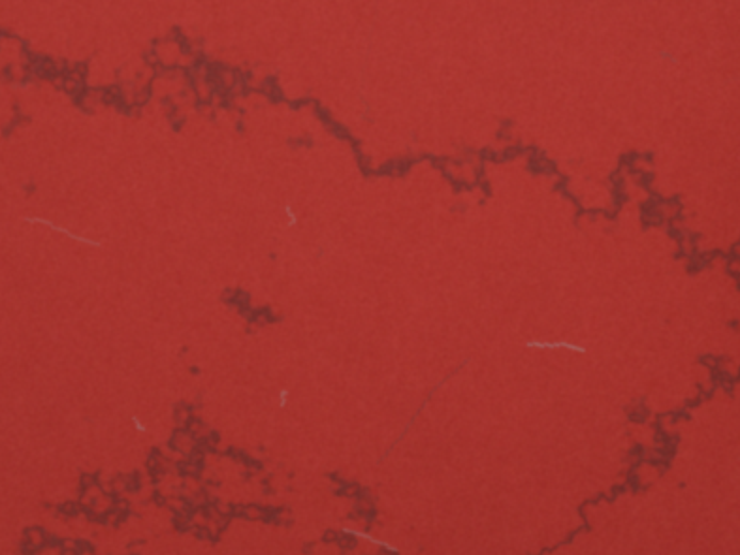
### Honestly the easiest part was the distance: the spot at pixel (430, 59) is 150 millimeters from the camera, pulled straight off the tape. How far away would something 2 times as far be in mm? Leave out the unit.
300

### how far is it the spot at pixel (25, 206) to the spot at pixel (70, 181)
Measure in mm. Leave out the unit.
10

